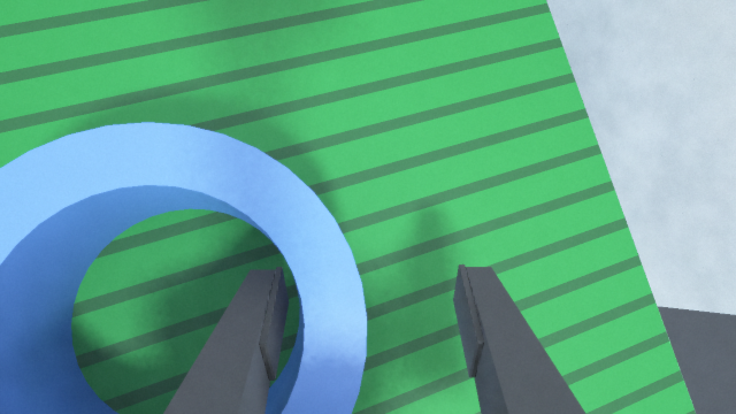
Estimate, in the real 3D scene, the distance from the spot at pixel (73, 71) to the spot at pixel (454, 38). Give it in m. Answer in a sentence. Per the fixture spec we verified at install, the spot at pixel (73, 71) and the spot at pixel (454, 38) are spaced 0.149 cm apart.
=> It looks closer to 0.149 m, so I'd double-check that 0.149 cm.
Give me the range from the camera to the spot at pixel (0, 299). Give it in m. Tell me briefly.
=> 0.108 m, roughly.
